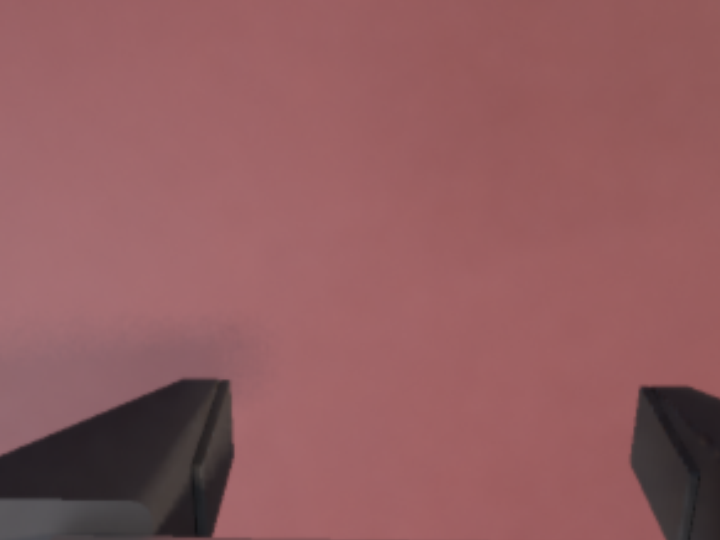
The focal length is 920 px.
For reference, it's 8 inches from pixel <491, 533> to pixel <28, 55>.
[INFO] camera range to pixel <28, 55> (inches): 10
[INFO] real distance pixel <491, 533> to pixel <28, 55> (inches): 8
